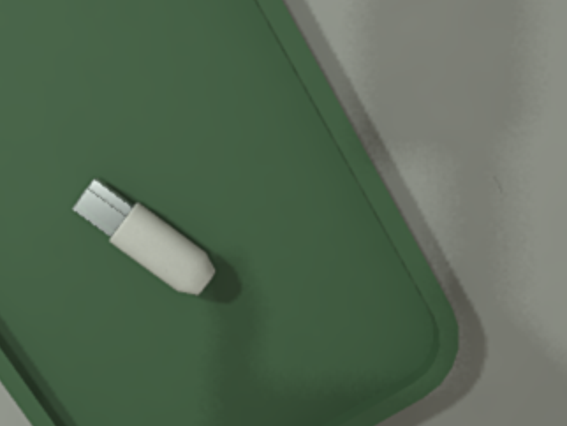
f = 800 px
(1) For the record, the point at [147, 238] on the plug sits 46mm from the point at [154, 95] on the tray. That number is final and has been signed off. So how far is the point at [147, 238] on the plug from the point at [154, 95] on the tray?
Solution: 46mm.
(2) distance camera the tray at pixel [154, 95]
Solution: Roughly 261mm.
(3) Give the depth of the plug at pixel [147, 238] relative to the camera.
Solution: Roughly 255mm.
